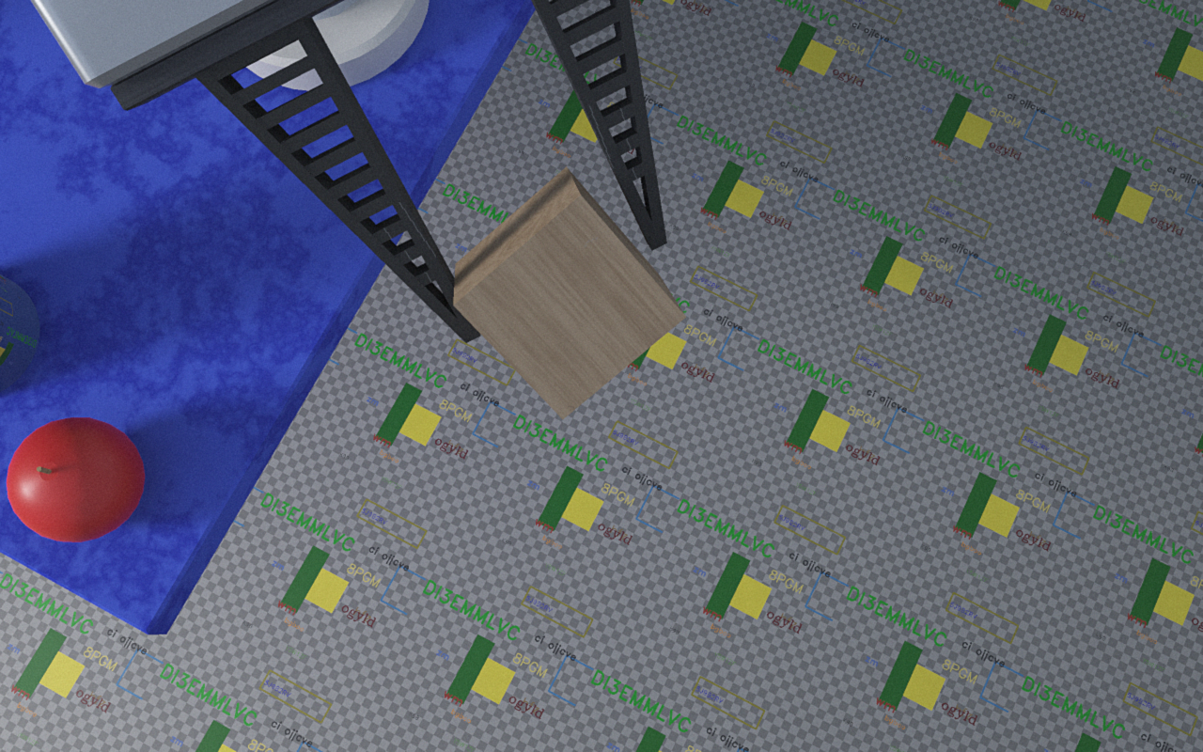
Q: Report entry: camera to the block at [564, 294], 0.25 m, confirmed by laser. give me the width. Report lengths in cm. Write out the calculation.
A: Distance from the camera = 25.0 cm (from the question)
Edge pixels: (498, 351), (628, 240)
Span in the image = sqrt((628 - 498)**2 + (351 - 240)**2) = 171 px
Focal length ~ 1090 px
True span = distance from the camera * span in the image / focal length = 25.0 * 171 / 1090 = 3.9 cm
